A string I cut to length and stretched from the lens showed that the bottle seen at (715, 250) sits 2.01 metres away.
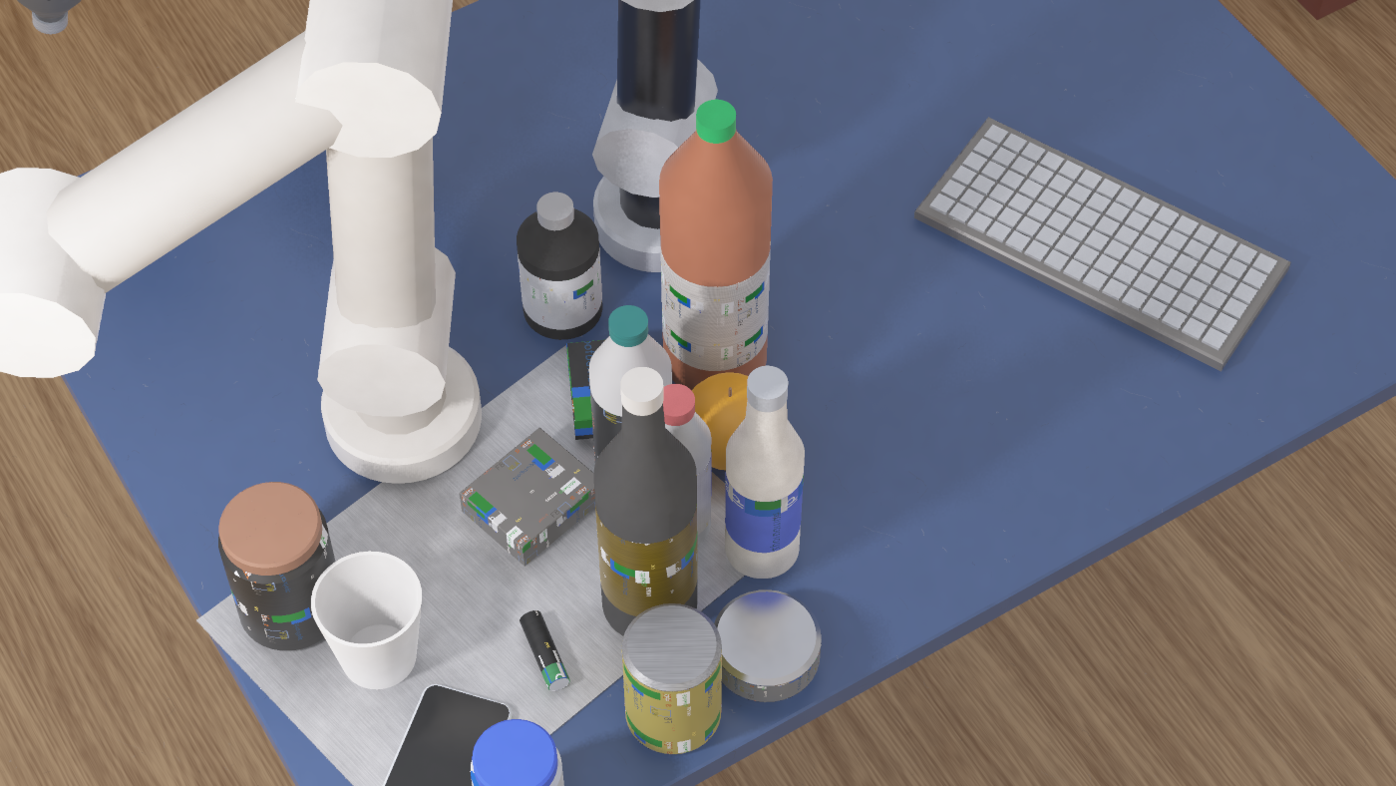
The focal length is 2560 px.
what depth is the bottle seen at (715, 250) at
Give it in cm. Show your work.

Depth ≈ 201.0 cm, as given
So the depth is 201.0 cm.
